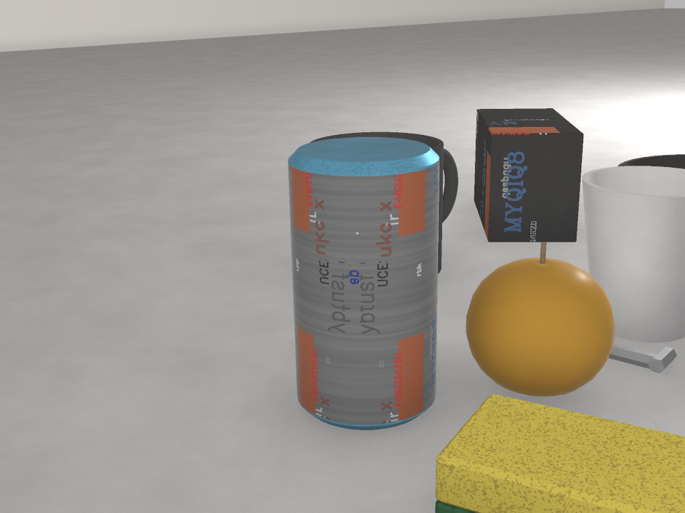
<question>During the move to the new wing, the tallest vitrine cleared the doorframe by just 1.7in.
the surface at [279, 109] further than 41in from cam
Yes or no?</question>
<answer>yes</answer>
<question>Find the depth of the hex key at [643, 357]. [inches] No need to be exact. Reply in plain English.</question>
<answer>Depth: 17in.</answer>
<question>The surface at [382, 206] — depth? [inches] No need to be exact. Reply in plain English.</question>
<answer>I'd say 14in.</answer>
